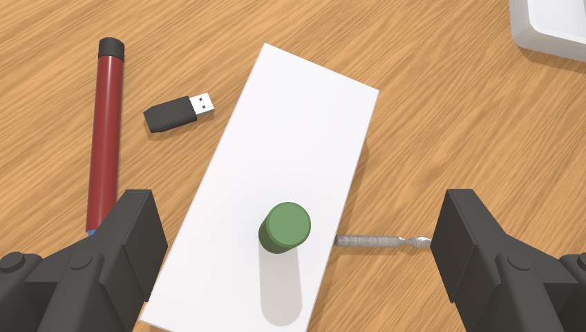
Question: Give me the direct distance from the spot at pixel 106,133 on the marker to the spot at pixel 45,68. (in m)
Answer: 0.065 metres

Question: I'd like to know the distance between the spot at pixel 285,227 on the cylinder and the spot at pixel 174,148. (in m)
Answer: 0.107 metres

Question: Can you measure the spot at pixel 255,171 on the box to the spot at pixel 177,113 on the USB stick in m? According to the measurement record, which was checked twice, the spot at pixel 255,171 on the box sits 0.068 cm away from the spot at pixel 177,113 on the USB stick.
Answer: It looks closer to 0.068 metres, so I'd double-check that 0.068 cm.

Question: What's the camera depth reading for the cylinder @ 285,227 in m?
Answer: 0.157 metres

